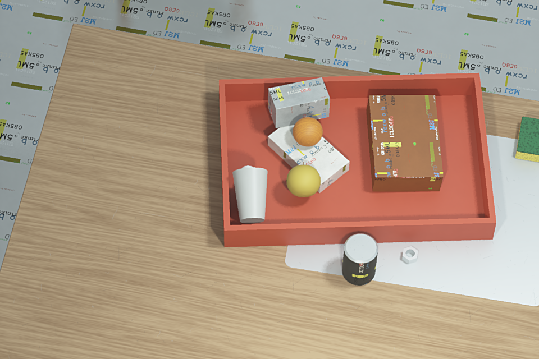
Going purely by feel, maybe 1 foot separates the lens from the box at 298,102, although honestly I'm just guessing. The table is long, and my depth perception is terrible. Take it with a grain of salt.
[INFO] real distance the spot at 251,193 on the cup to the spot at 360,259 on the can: 1 foot
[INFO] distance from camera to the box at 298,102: 16 feet
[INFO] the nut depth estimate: 15 feet
